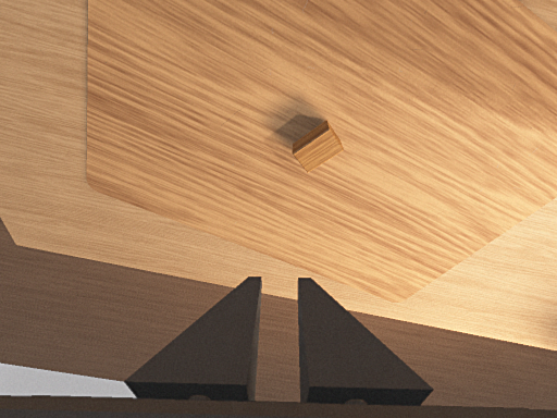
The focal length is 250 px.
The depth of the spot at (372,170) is 0.346 m.
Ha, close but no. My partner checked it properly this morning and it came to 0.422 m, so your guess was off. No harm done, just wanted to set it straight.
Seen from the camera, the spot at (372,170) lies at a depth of 0.422 m.
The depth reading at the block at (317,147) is 0.363 m.
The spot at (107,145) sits 0.423 m from the camera.
